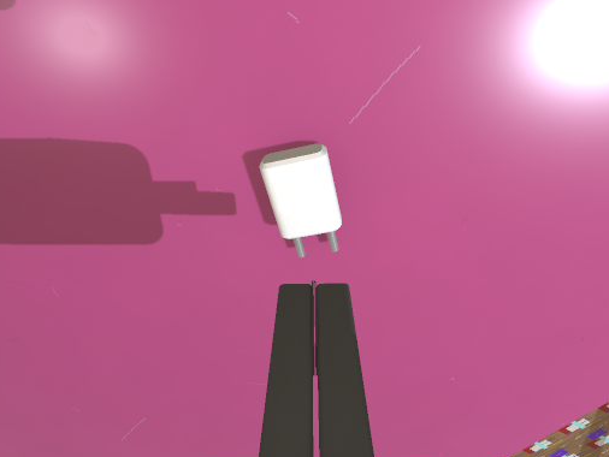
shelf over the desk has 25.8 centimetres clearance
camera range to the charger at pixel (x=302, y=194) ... 17.6 centimetres
